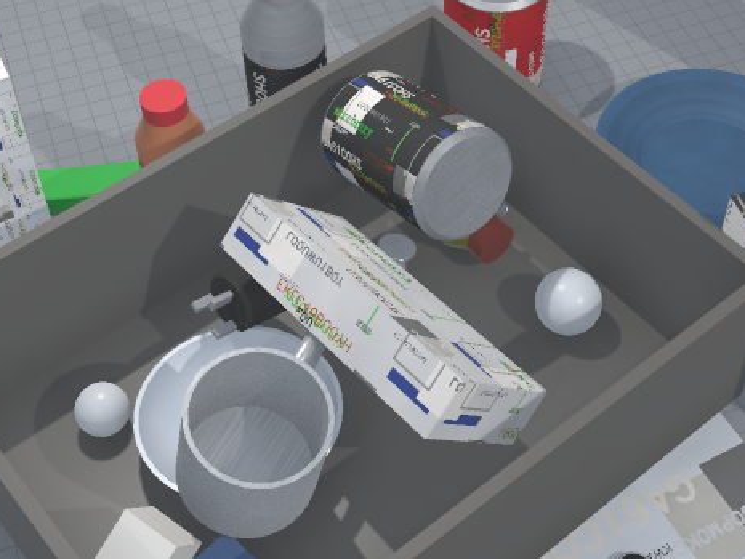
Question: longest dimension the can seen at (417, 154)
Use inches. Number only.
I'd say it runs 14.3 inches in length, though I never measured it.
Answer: 4.9

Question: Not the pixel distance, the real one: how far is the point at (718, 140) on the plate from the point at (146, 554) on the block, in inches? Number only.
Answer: 20.1

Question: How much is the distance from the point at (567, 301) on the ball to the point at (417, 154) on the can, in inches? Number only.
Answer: 5.6

